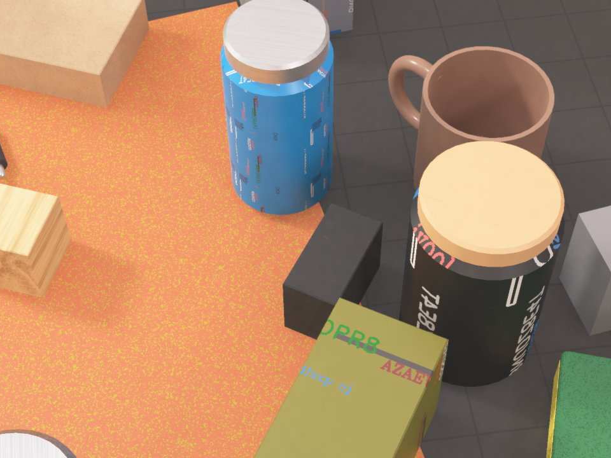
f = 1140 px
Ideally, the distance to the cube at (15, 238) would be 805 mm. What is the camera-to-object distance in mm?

674

